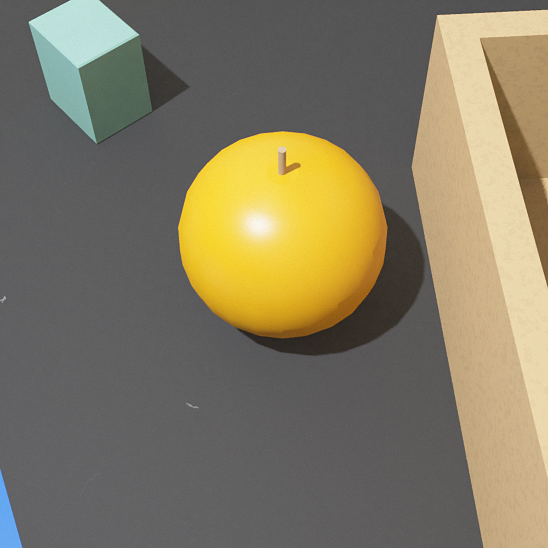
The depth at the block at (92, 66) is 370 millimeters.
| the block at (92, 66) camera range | 370 millimeters. |
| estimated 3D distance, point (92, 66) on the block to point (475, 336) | 187 millimeters. |
